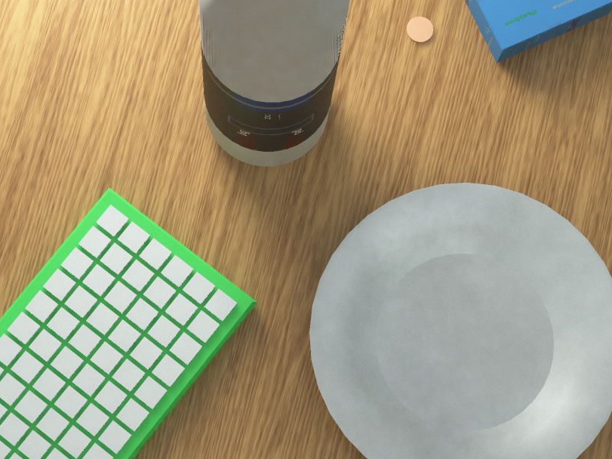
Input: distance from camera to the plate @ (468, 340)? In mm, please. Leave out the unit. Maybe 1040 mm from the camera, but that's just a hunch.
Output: 1170
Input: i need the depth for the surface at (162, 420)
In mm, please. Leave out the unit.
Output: 1142
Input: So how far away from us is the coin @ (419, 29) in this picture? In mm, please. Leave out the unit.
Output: 1220
